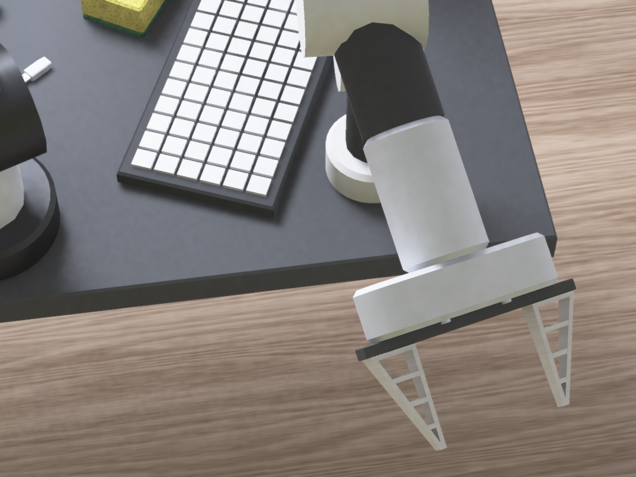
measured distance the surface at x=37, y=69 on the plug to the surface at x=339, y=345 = 79.6 cm
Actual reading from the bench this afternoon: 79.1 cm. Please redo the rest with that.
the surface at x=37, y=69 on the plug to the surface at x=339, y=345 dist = 79.1 cm
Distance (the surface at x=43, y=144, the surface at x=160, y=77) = 20.1 cm
